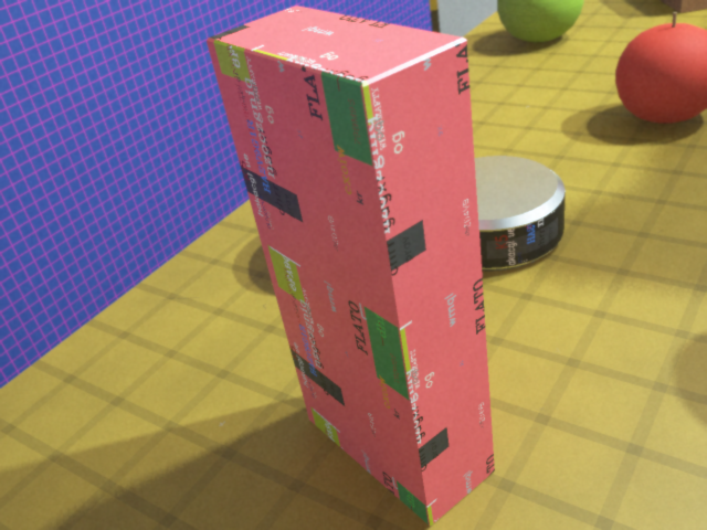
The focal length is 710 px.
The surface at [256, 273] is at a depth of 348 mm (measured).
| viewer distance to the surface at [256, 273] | 348 mm |
